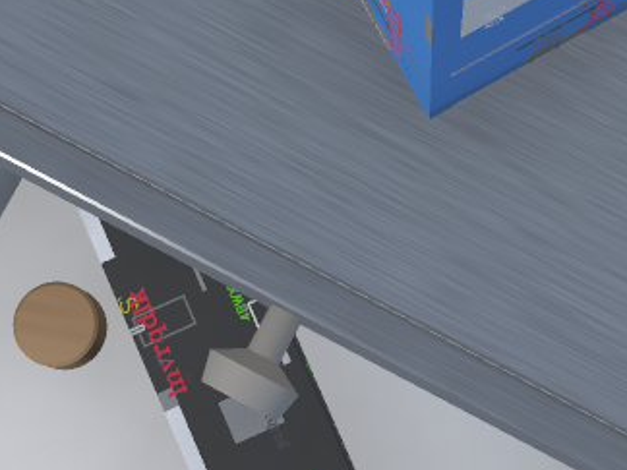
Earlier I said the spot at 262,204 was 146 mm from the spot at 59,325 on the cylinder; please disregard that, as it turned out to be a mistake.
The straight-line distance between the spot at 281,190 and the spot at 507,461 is 193 mm.
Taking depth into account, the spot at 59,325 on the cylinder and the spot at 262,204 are 168 mm apart.
